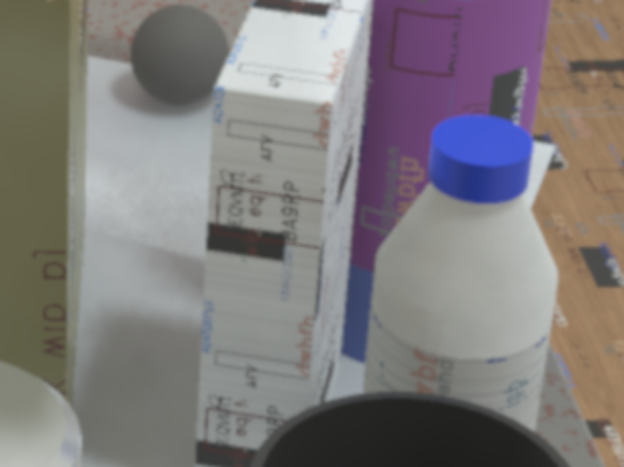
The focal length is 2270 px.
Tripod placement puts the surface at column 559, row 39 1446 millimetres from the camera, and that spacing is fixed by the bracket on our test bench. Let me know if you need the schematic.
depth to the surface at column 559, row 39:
1446 millimetres
